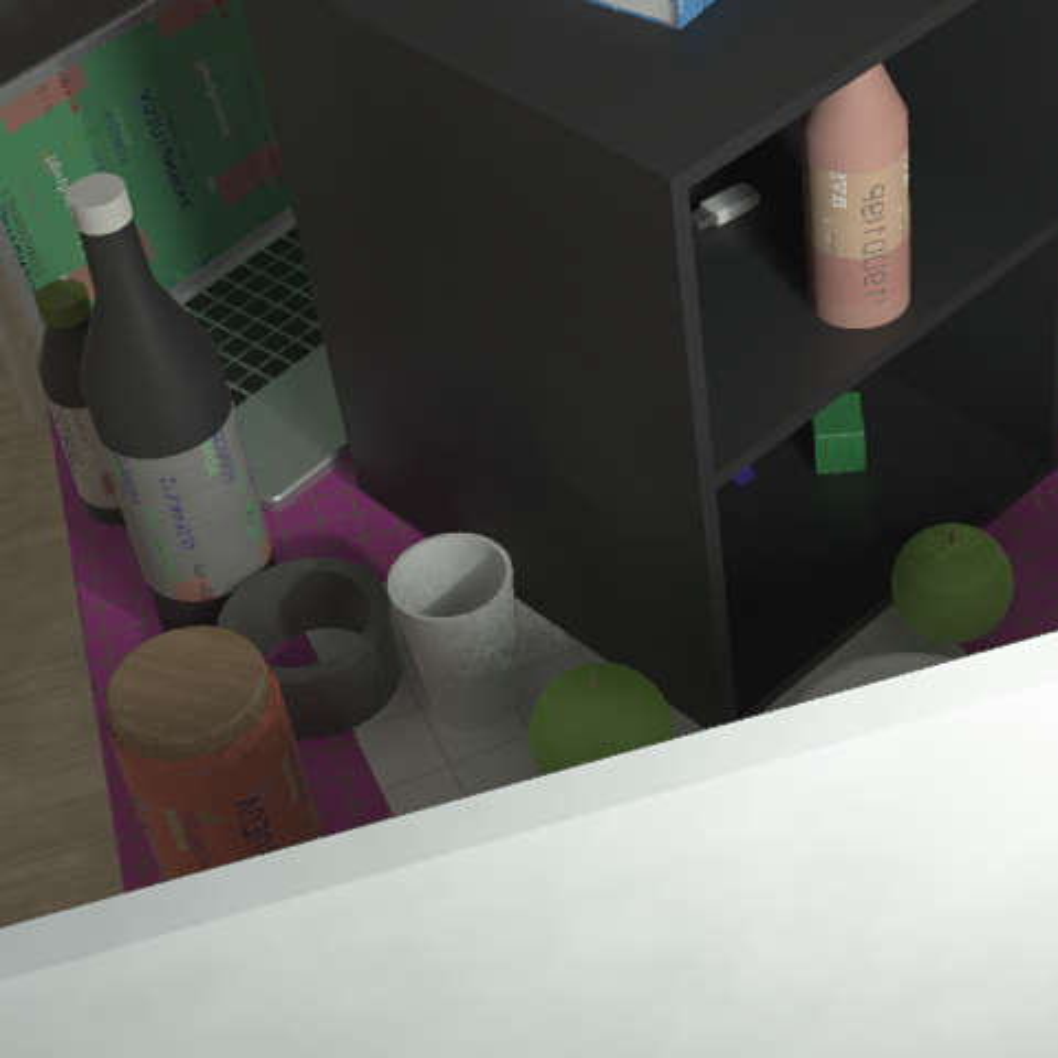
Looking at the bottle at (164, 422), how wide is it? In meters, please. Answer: I'd estimate 0.07 m.
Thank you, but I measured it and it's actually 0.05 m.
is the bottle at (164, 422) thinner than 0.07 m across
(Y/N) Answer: Y
